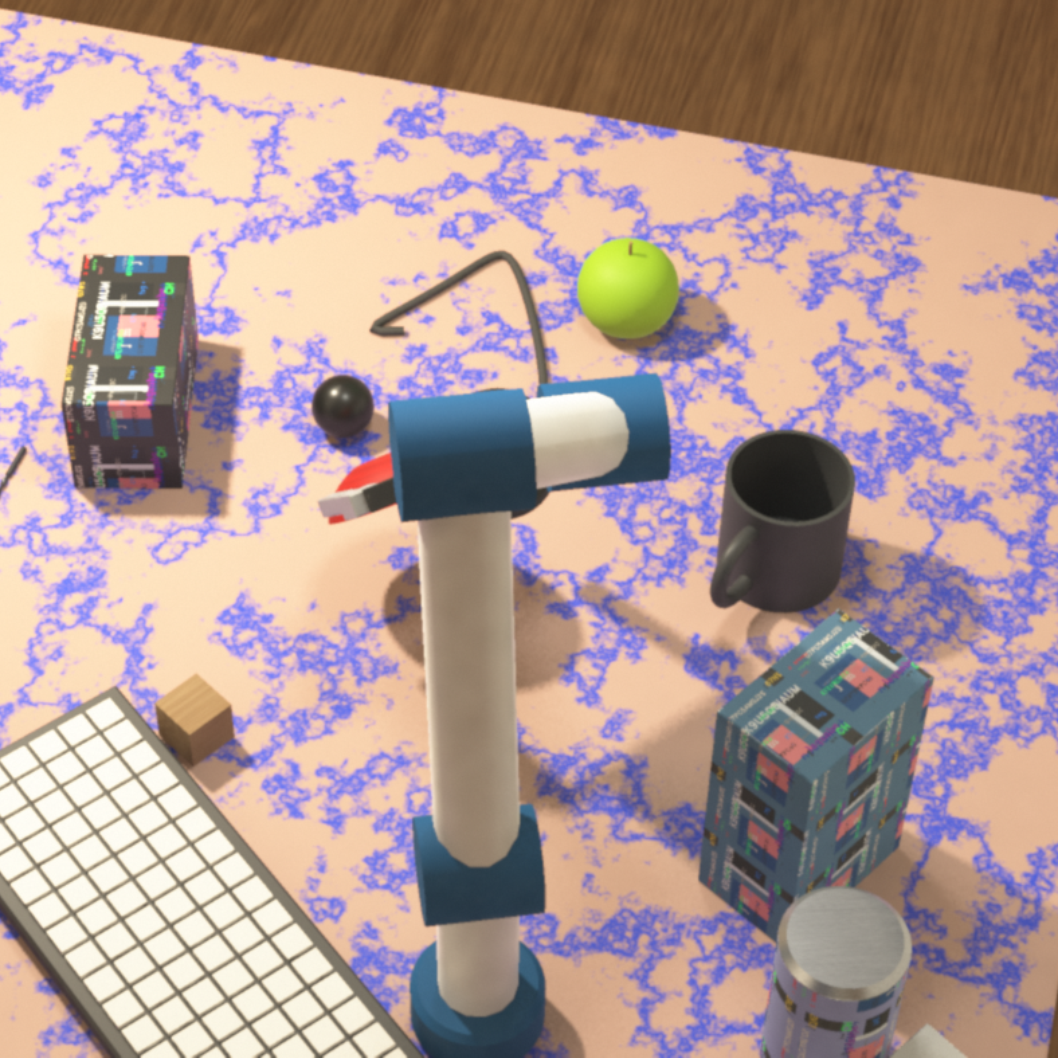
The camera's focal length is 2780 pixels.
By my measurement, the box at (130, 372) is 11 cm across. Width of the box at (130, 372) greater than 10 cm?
Yes.
